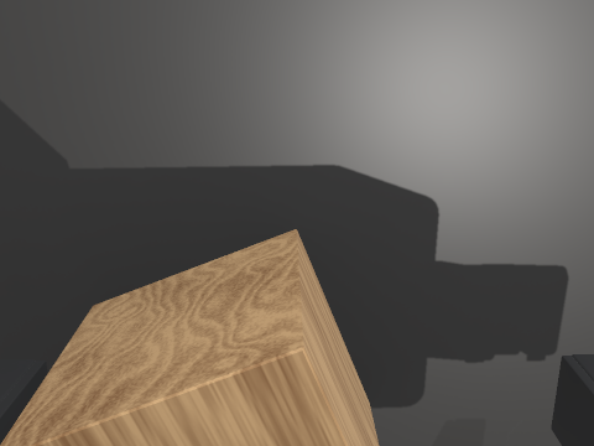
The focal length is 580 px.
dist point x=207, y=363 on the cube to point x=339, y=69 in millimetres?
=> 66
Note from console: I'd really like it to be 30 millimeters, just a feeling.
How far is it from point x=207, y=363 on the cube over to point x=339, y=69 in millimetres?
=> 66
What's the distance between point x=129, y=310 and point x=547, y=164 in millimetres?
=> 98
